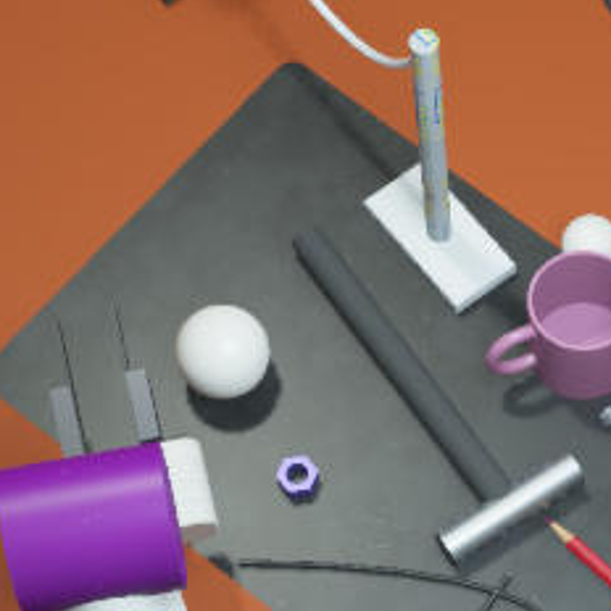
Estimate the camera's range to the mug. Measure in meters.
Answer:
about 2 m
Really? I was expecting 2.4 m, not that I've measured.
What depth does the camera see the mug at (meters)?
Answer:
about 2 m
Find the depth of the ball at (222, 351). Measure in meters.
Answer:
about 2 m
